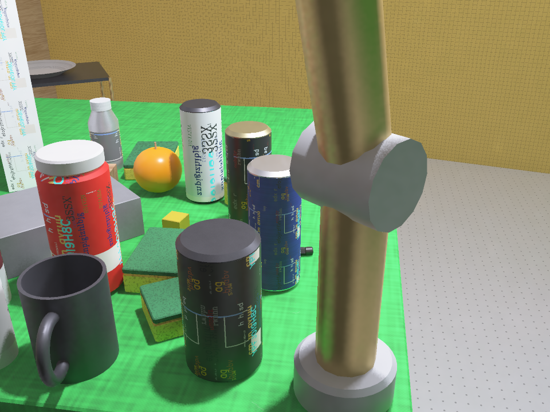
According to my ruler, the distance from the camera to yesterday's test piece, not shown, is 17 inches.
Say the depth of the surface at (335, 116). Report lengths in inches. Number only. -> 13
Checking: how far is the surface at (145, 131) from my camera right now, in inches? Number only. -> 41
